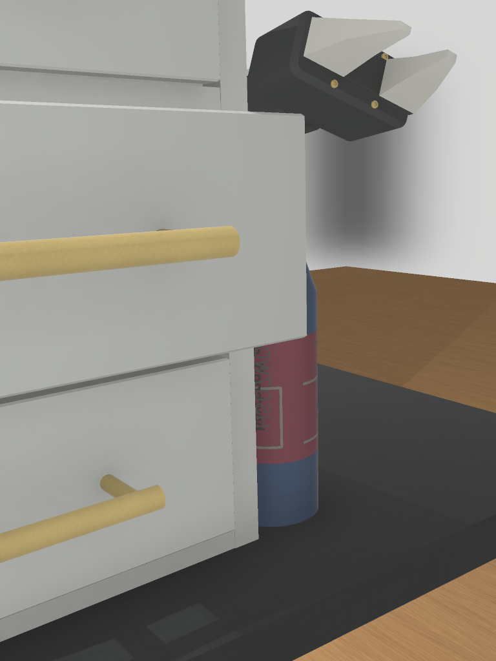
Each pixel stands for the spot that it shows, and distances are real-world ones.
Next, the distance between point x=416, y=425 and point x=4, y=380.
43.4 centimeters
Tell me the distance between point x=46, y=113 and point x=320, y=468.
35.3 centimeters
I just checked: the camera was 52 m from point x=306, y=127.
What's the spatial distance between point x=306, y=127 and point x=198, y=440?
25.9 centimeters
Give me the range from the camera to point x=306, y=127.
I think there's been a mix-up: it looks like 52.4 centimeters, not 52 m.
